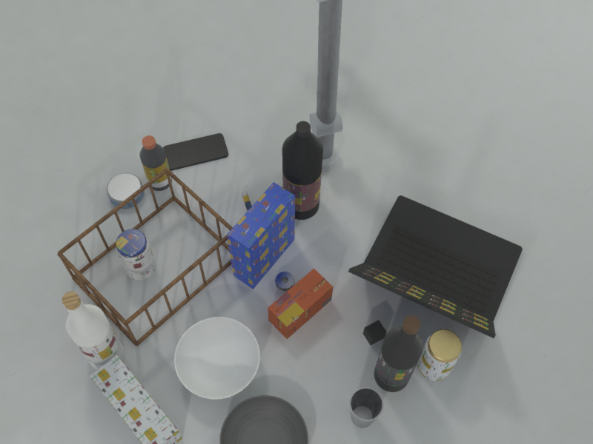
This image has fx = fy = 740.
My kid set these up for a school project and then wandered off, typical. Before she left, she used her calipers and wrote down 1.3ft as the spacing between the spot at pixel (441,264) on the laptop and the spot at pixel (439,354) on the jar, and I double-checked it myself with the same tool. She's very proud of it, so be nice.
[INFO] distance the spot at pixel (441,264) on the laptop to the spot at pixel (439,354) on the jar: 1.3ft
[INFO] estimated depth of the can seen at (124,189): 7.9ft
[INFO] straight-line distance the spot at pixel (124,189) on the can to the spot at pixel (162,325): 1.6ft
